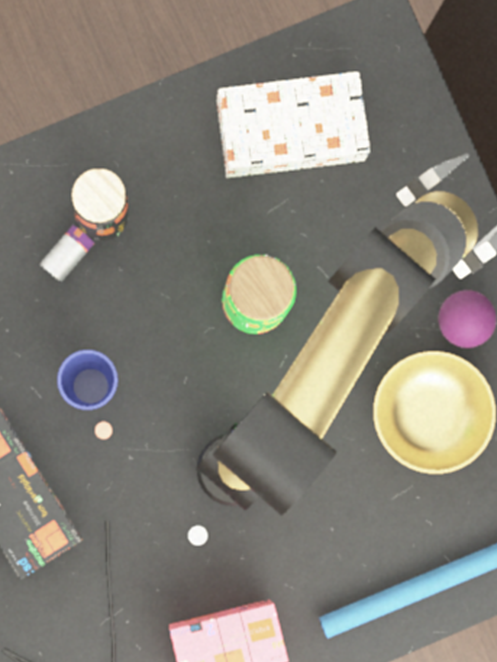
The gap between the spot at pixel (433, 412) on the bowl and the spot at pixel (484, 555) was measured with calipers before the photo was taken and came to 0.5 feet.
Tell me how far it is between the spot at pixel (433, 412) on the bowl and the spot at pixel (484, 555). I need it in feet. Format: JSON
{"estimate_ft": 0.5}
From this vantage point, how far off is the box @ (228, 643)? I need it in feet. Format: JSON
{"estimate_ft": 5.7}
